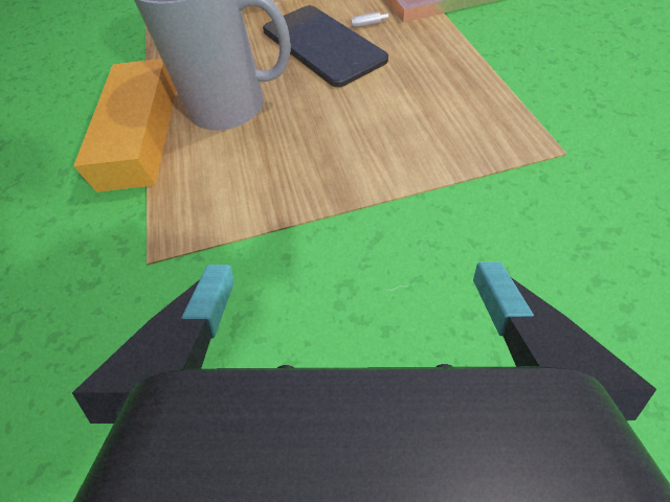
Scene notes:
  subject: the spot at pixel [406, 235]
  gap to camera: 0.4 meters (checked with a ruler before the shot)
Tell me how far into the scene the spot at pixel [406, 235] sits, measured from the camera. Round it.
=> 0.4 meters
